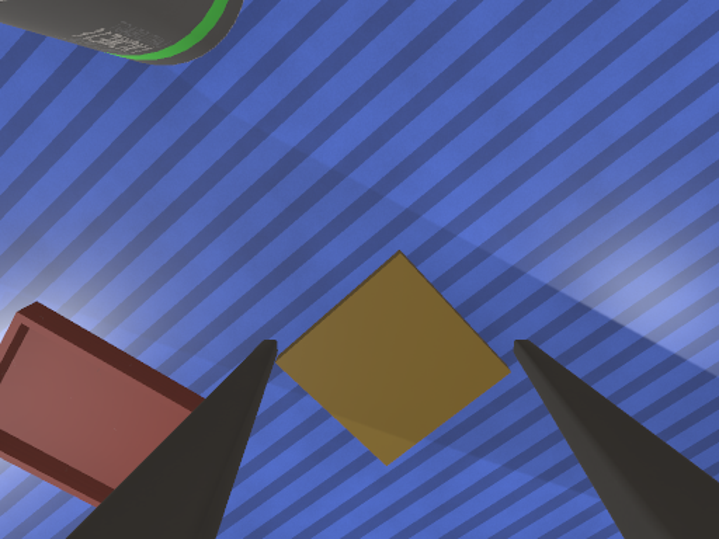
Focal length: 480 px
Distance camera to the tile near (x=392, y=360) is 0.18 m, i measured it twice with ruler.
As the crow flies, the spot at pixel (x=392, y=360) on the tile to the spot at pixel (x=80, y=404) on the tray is 0.13 m.
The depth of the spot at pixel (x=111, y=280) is 0.18 m.
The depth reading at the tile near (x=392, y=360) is 0.18 m.
